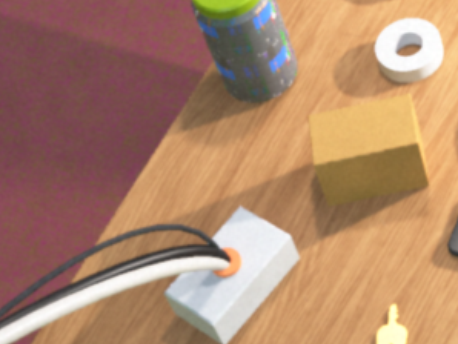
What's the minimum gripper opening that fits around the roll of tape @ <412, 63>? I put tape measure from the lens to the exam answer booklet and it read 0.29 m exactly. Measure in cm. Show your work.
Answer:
Depth ≈ 156.2 cm
Opposite edges: (379, 58), (440, 42)
Apparent size = √((440 - 379)² + (58 - 42)²) = 63 px
Focal length ≈ 1580 px
Real size = depth · apparent size / focal length = 156.2 · 63 / 1580 = 6.2 cm
